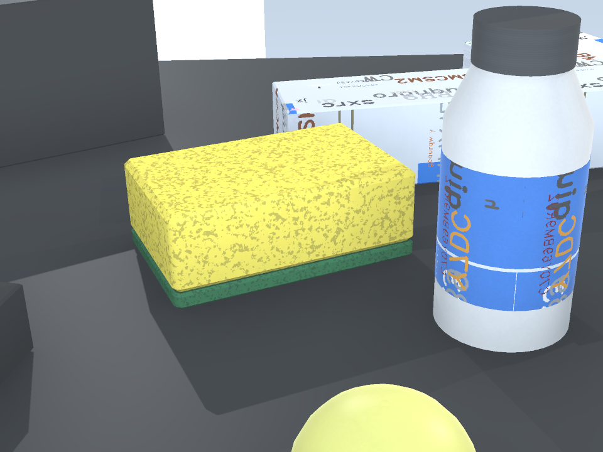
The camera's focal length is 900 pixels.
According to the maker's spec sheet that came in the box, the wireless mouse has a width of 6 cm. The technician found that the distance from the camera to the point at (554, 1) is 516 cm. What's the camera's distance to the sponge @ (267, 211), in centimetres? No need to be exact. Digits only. 37
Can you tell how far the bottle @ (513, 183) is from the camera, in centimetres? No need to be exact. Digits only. 31
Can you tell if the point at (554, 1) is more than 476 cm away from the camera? yep
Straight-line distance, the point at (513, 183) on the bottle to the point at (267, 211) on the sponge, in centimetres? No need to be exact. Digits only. 11
